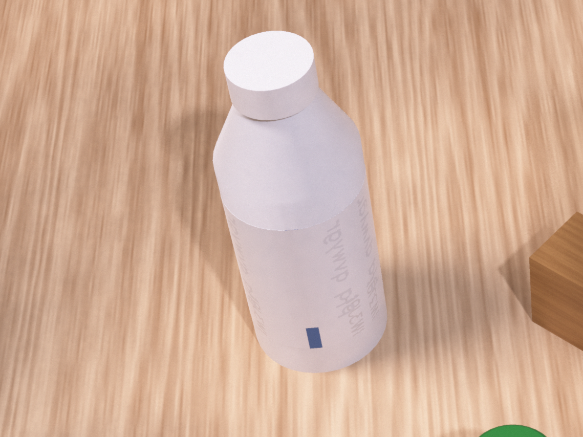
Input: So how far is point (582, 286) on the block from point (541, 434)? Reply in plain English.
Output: Measured point to point, point (582, 286) on the block and point (541, 434) are 0.077 m apart.
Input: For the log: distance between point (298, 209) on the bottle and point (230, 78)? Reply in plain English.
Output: As the crow flies, point (298, 209) on the bottle to point (230, 78) is 0.051 m.
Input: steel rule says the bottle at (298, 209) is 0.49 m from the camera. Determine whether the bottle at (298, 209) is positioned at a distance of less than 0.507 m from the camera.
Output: Yep.
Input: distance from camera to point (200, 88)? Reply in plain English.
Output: Point (200, 88) has a depth from the camera of 0.669 m.
